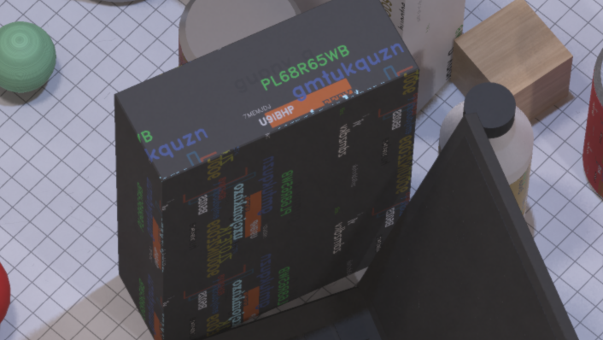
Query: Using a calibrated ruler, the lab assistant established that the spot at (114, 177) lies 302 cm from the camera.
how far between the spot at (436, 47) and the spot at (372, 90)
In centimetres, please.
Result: 19 cm
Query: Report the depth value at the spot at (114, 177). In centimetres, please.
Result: 302 cm
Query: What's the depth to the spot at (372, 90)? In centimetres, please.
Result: 282 cm
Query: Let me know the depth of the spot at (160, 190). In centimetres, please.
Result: 280 cm
